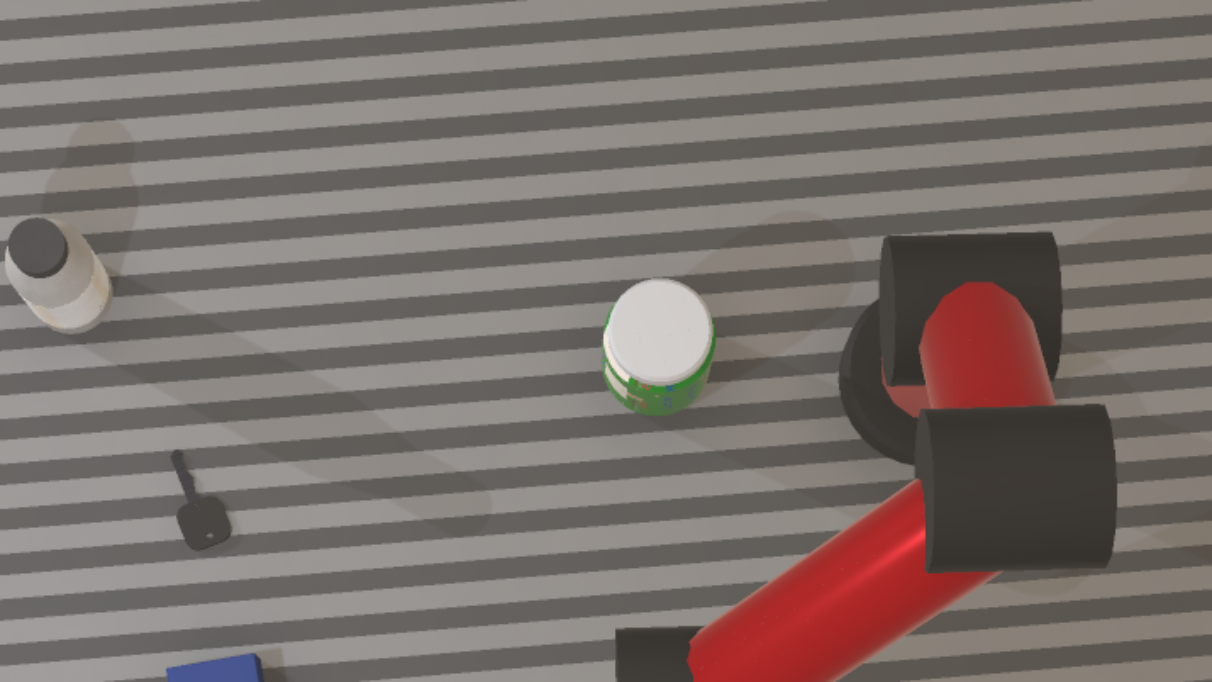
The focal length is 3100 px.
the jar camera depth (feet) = 5.5
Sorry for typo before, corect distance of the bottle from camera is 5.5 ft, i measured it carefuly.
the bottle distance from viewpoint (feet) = 5.5
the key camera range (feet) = 5.8
